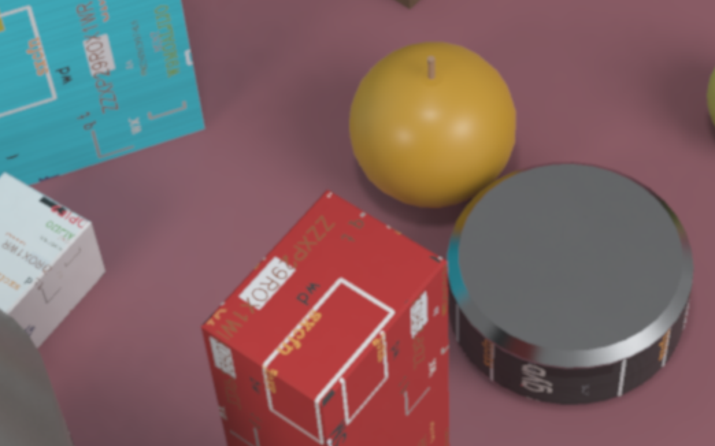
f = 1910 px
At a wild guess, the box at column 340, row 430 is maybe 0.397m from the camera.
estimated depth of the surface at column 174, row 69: 0.705m
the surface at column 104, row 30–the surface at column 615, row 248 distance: 0.195m
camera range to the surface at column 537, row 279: 0.653m
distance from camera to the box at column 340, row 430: 0.474m
